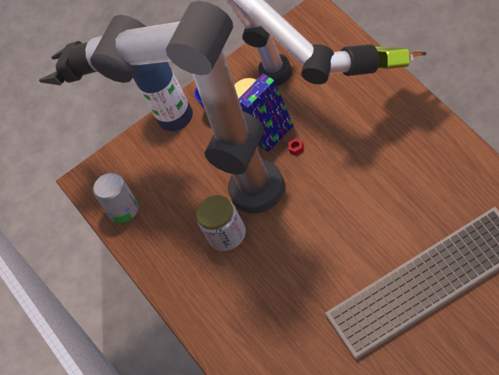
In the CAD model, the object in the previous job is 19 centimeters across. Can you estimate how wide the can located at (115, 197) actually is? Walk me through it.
Distance from the camera ≈ 306.3 cm
Opposite edges: (102, 206), (128, 189)
Span in pixels = √((128 − 102)² + (206 − 189)²) = 31 px
Focal length ≈ 1350 px
Actual span = distance from the camera × span in pixels ÷ focal length = 306.3 × 31 ÷ 1350 = 7.0 cm
